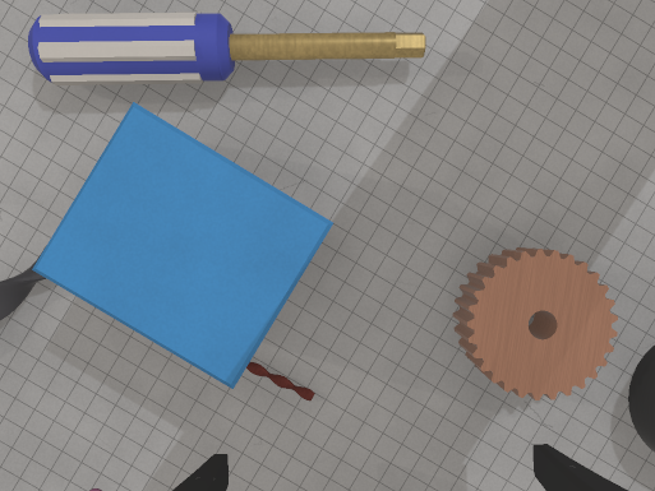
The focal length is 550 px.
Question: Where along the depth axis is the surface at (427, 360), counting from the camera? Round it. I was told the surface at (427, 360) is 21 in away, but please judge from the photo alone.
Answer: Roughly 8 in

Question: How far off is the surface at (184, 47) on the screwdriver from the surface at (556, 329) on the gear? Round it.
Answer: Roughly 6 in

